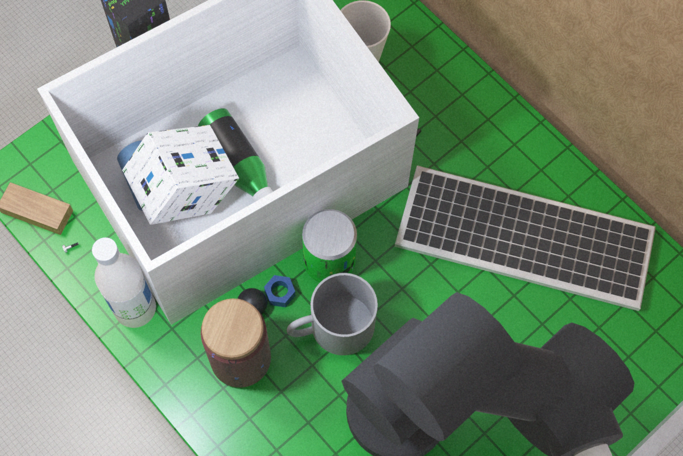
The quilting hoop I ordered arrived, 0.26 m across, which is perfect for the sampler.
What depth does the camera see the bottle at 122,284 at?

1.42 m

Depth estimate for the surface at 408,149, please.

1.52 m

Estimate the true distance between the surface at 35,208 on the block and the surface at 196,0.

1.15 m

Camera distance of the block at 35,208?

1.6 m

